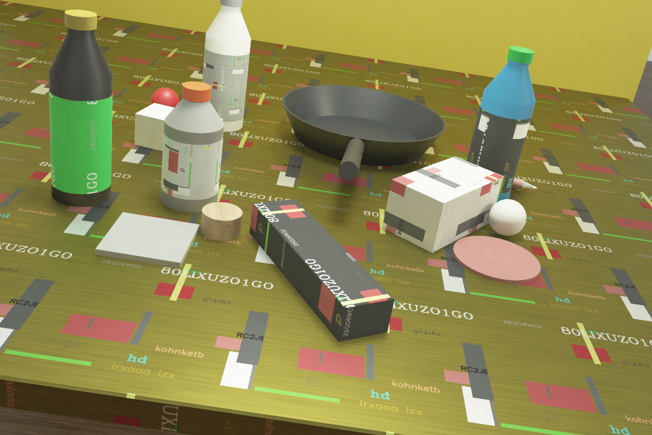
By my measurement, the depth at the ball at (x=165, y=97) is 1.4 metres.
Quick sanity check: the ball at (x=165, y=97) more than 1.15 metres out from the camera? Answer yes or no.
Yes.
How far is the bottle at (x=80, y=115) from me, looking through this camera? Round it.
Roughly 0.99 metres.
